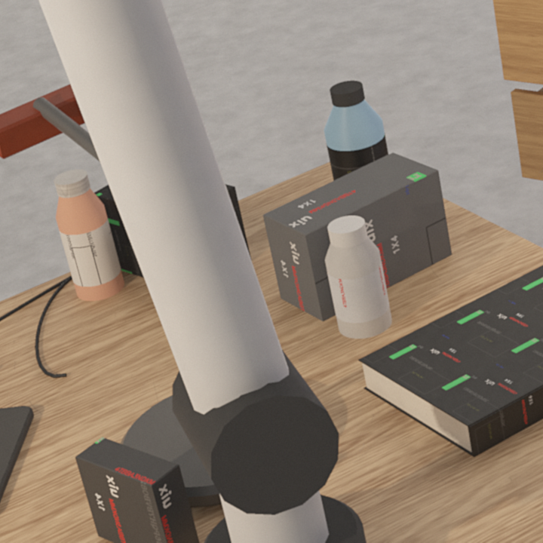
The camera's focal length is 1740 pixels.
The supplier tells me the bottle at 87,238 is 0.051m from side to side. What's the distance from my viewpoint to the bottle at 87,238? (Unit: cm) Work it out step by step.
True span ≈ 5.1 cm (from the question)
Edge pixels: (62, 241), (109, 228)
Span in the image = √((109 − 62)² + (241 − 228)²) = 49 px
Depth = focal length × true span / span in the image = 1740 × 5.1 / 49 = 181.1 cm
